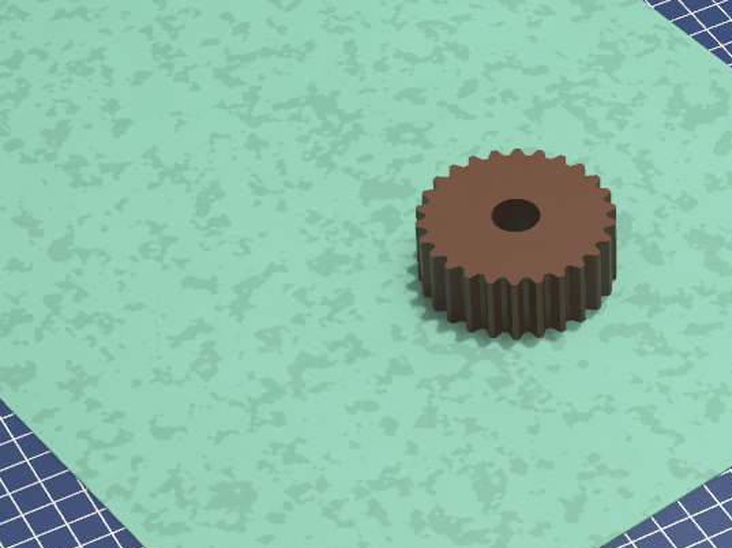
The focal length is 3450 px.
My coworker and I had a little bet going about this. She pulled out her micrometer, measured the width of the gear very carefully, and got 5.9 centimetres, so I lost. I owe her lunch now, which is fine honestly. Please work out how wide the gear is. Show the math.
Physical size ≈ 5.9 cm (from the question)
Answer: 5.9 cm
